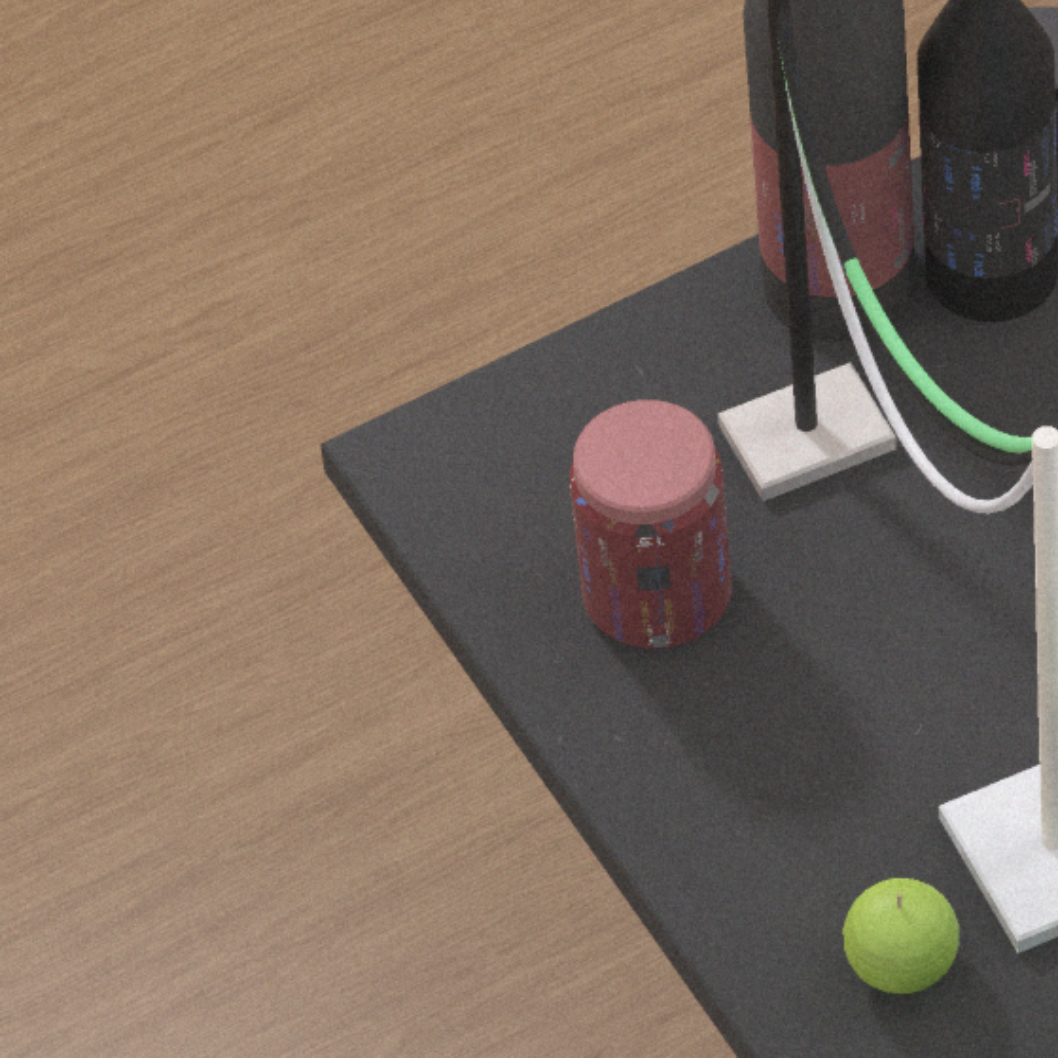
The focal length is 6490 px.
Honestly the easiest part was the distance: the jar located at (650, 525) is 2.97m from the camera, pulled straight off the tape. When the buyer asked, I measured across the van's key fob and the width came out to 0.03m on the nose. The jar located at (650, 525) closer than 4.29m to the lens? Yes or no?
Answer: Yes.
